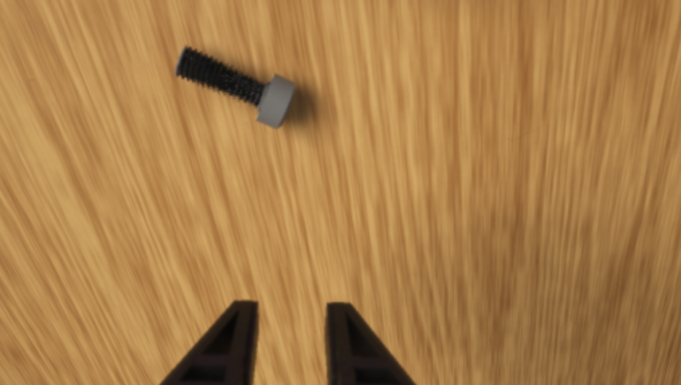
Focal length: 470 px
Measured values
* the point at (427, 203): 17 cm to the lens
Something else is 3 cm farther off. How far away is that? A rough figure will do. 20 cm.
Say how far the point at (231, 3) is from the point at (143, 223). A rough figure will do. Around 8 cm.
